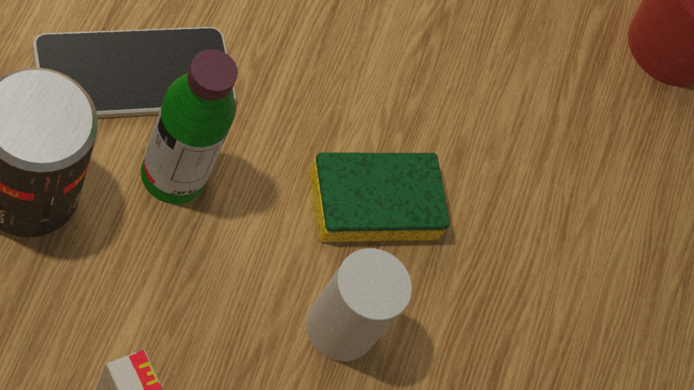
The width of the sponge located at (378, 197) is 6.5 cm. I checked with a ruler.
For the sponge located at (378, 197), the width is 6.5 cm.
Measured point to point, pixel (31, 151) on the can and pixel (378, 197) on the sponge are 26.7 cm apart.
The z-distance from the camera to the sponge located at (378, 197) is 103.2 cm.
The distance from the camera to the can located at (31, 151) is 88.1 cm.
